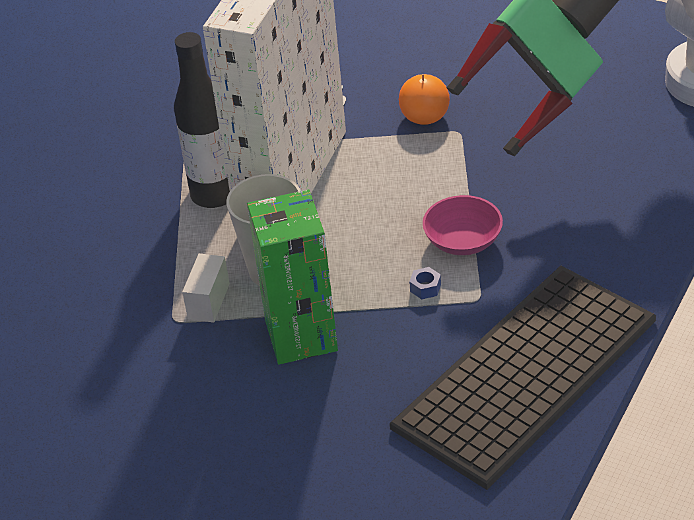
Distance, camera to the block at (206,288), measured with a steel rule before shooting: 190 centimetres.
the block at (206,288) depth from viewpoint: 190 centimetres
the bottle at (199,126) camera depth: 198 centimetres
